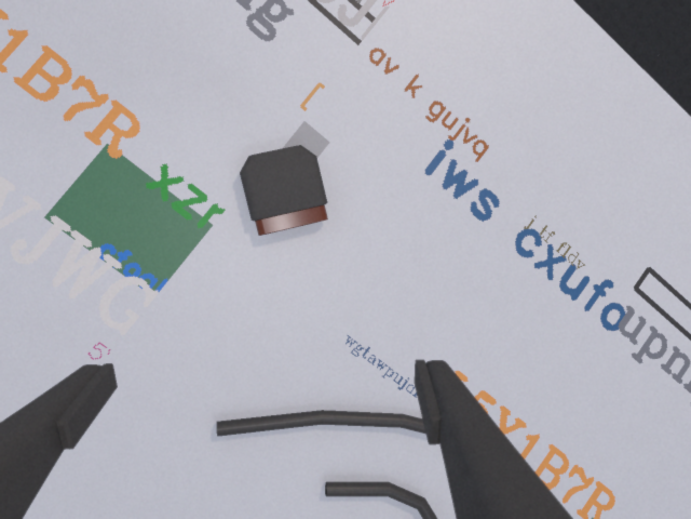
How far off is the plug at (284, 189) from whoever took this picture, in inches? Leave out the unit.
8.7
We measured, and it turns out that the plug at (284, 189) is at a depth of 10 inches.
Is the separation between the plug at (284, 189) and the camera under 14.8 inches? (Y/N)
Y
